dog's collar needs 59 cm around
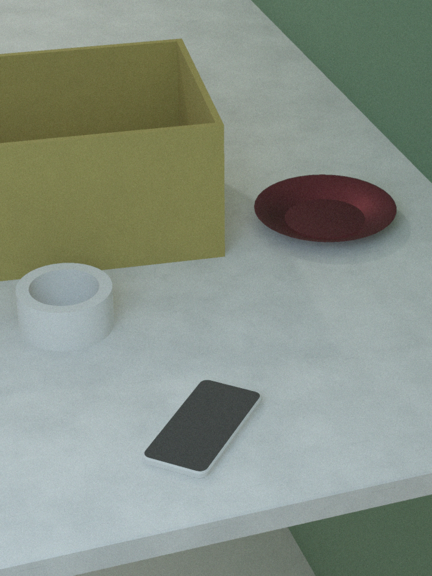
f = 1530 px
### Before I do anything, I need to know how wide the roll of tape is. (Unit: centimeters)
10

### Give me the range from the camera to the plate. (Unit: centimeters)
189

